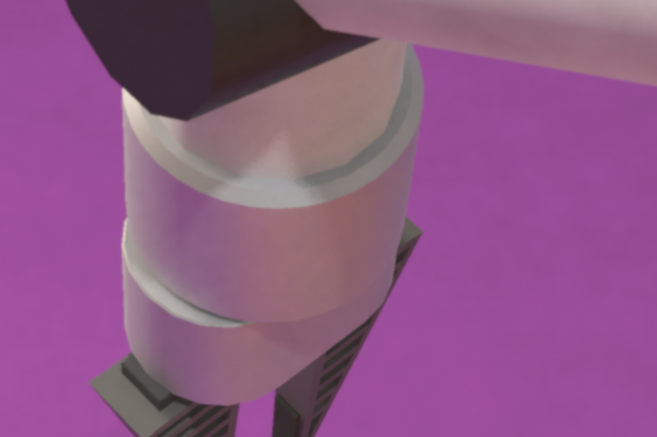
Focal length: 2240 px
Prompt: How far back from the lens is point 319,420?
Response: approx. 70.6 centimetres

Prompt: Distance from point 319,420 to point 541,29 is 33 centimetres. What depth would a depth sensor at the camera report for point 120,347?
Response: approx. 182 centimetres

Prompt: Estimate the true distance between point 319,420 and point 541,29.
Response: 33 centimetres

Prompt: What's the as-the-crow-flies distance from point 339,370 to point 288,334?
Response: approx. 9.9 centimetres

